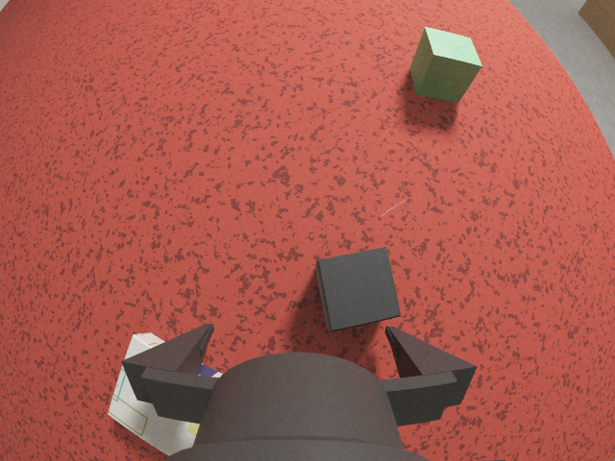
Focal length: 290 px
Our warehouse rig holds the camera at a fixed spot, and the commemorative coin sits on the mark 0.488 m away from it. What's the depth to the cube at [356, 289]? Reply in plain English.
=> The scene depth at the cube at [356, 289] is 0.124 m.
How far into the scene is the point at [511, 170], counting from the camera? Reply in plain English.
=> The distance between the lens and the point at [511, 170] is 0.174 m.
